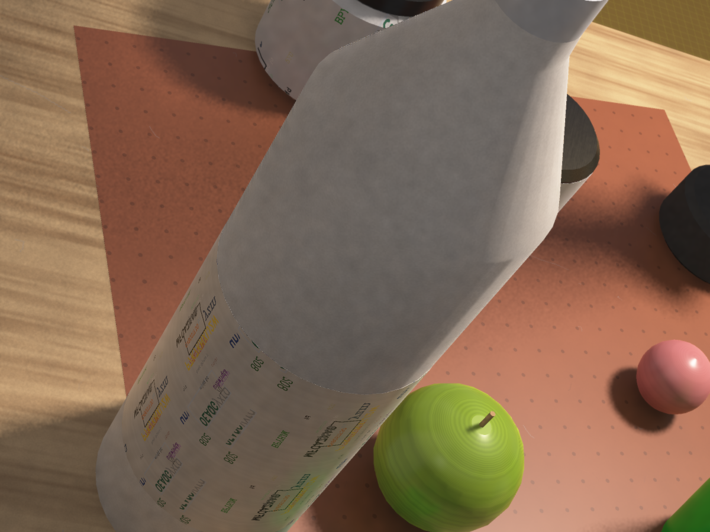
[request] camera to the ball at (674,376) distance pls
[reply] 27 in
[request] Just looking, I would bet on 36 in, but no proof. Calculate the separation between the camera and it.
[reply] 27 in
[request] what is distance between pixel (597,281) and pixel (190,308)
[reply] 14 in
